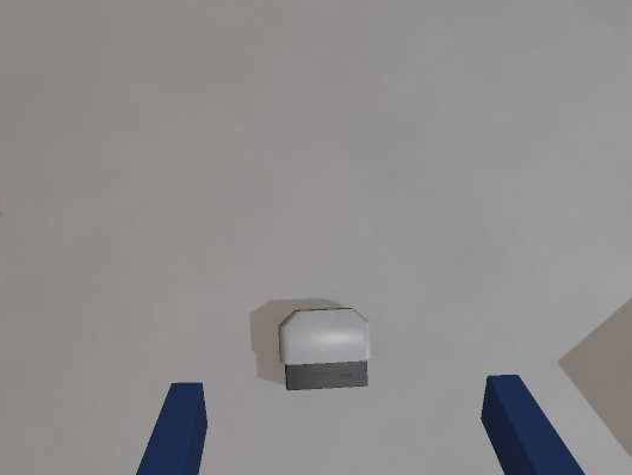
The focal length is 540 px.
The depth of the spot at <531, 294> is 9.9 inches.
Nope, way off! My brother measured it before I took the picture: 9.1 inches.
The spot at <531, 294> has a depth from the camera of 9.1 inches.
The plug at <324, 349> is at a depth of 8.3 inches.
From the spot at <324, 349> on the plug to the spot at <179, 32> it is 5.5 inches.
